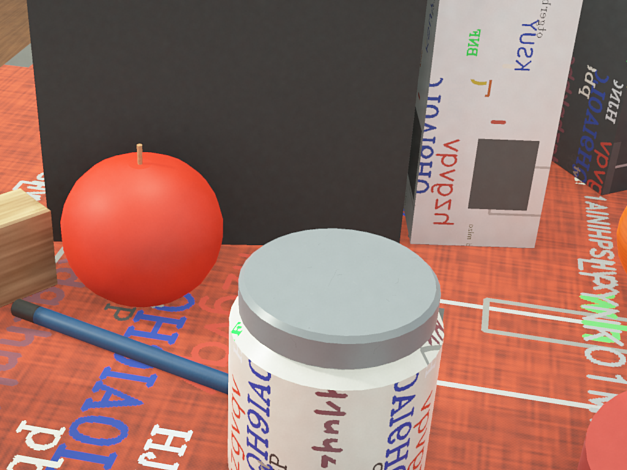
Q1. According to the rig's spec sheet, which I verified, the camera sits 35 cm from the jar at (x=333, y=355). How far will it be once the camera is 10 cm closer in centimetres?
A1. 25 cm

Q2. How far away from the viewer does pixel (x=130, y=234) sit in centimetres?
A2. 47.5 cm

